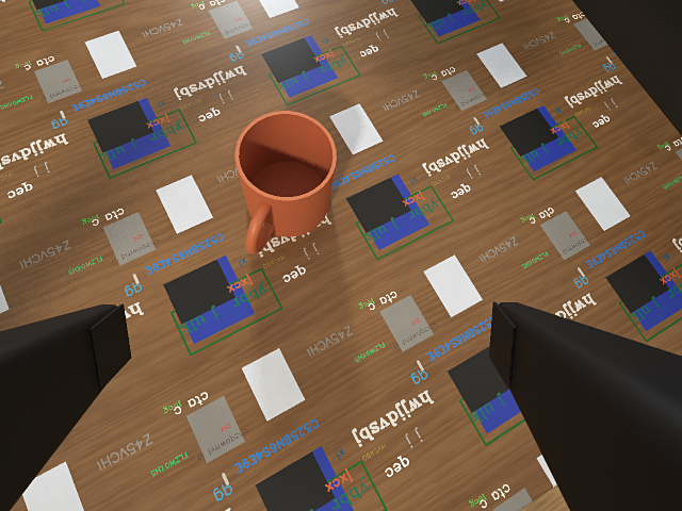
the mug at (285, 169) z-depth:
47 cm
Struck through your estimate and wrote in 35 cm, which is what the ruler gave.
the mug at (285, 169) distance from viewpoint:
35 cm
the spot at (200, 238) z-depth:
33.2 cm
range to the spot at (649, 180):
37.8 cm
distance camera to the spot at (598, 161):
38 cm
